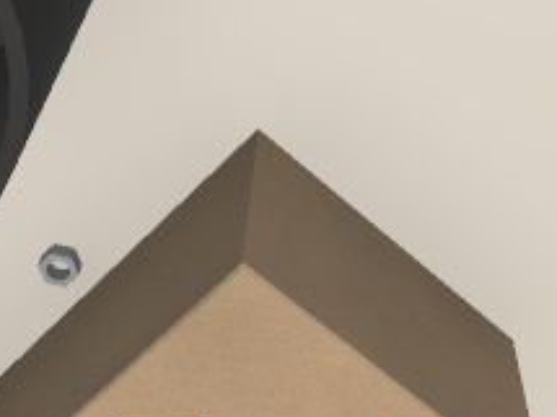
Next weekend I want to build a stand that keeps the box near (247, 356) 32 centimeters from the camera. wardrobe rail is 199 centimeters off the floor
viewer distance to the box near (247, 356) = 27 centimeters
